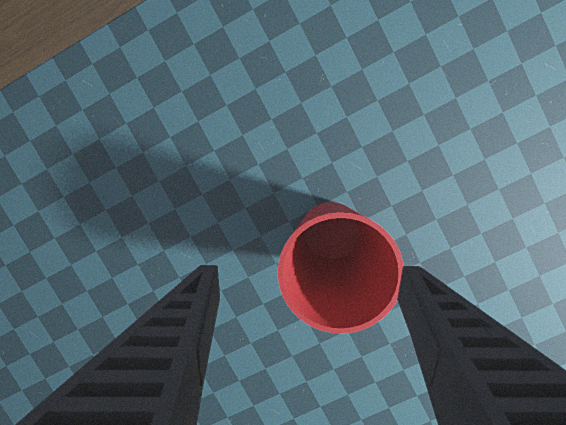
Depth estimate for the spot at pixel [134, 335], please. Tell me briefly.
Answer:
Around 10 cm.
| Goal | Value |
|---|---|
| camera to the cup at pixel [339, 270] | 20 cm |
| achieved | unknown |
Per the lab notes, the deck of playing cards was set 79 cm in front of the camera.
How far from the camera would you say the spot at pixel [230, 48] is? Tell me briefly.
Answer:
About 33 cm.
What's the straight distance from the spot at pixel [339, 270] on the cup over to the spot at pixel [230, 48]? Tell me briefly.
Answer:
Somewhere around 19 cm.
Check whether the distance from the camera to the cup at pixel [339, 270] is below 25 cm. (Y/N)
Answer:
N
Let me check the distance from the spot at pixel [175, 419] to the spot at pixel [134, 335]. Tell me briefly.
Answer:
Roughly 3 cm.
